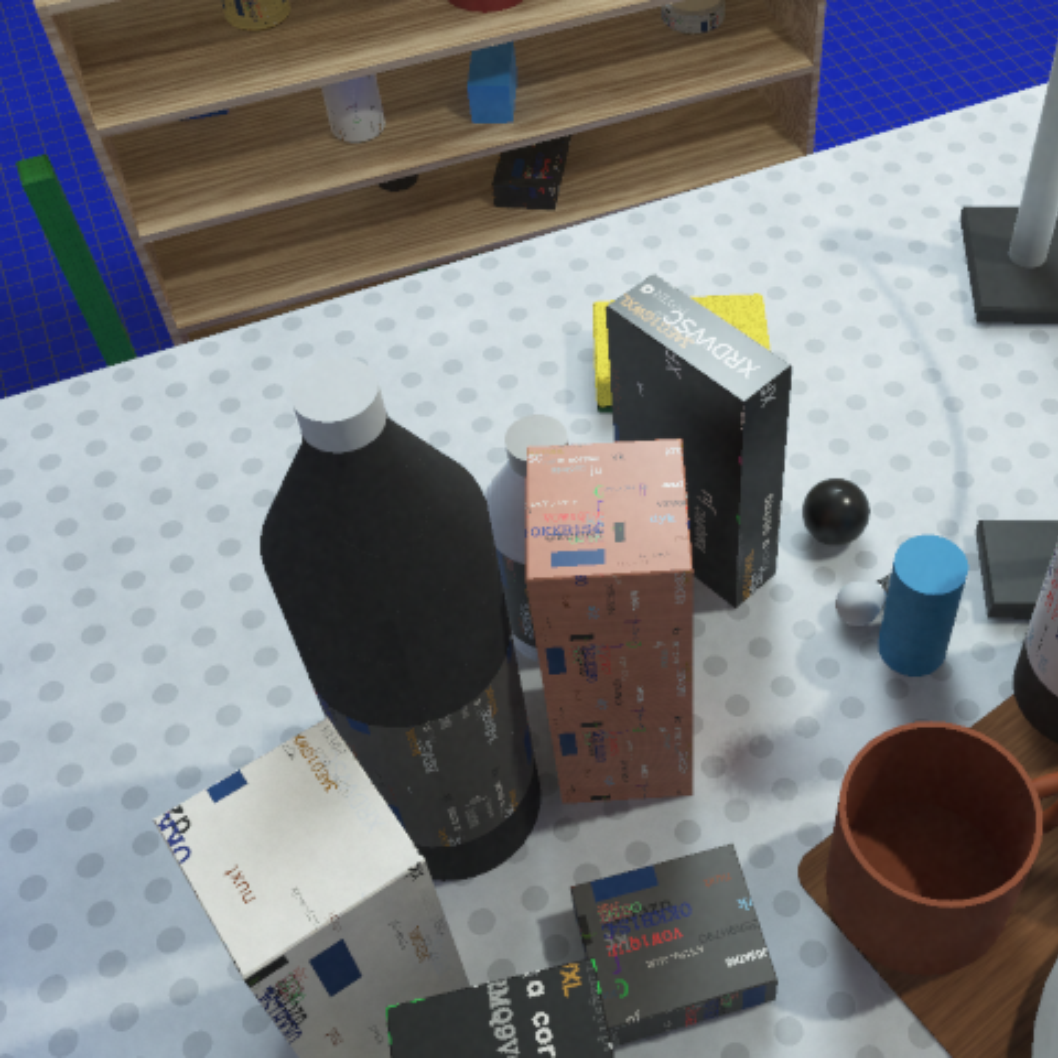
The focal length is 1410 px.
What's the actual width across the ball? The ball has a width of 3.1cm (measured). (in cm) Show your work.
Physical span ≈ 3.1 cm (as stated)
There's nothing to calculate: the width is 3.1 cm.
